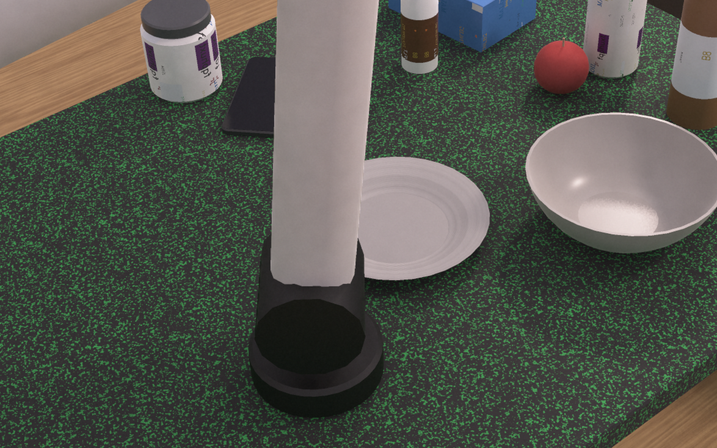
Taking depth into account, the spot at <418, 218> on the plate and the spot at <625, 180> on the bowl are 21 cm apart.
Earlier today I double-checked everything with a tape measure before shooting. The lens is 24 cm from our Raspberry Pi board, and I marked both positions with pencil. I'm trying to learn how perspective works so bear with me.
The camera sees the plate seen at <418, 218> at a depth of 118 cm.
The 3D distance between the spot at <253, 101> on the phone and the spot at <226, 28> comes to 133 cm.
